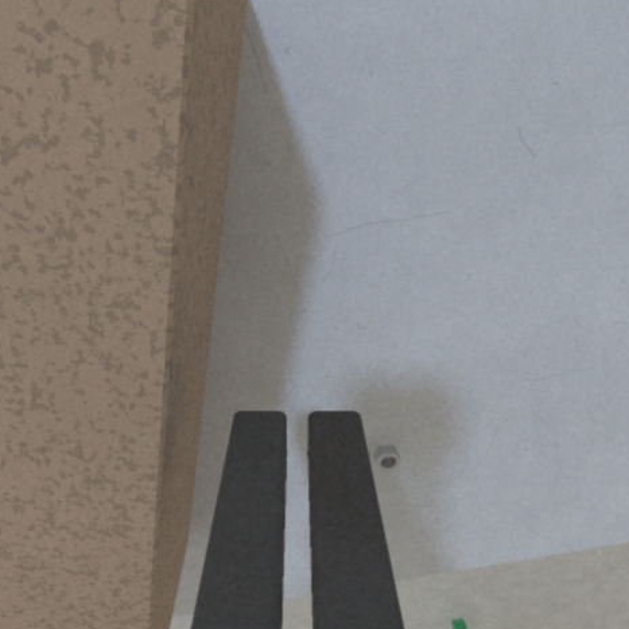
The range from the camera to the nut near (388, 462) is 19.4 centimetres.
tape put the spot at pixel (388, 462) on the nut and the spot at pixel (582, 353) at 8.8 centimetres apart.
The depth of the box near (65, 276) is 6.9 centimetres.
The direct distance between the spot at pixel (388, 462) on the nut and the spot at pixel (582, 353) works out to 8.8 centimetres.
